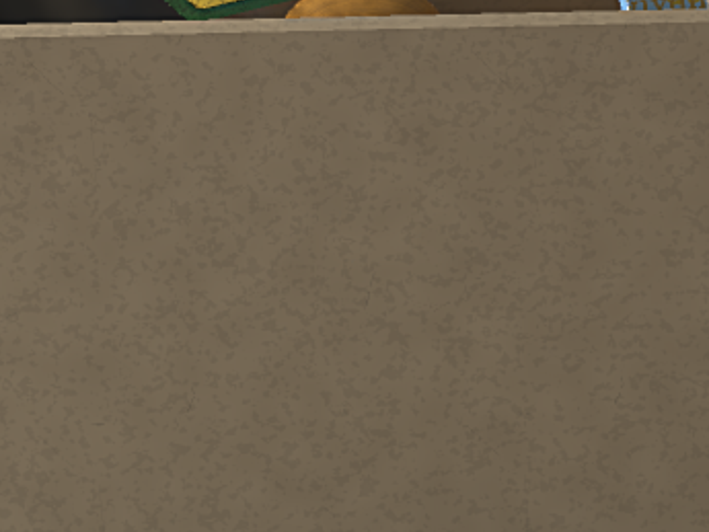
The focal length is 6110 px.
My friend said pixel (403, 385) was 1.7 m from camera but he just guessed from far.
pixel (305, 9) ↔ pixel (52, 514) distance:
0.3 m
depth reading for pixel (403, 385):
2.1 m
